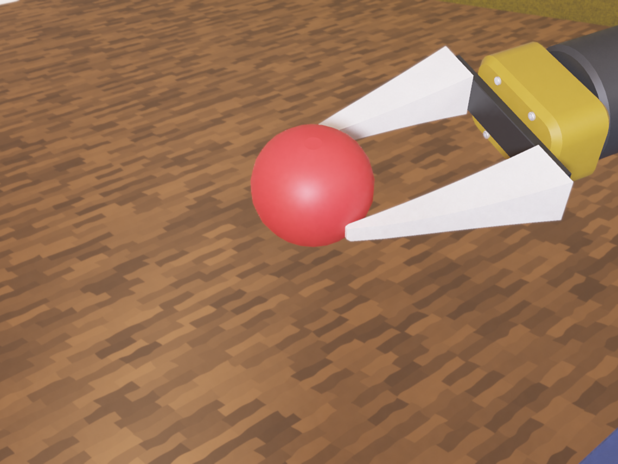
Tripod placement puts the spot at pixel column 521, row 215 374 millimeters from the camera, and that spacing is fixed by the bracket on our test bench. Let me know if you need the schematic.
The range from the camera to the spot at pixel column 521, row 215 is 374 millimeters.
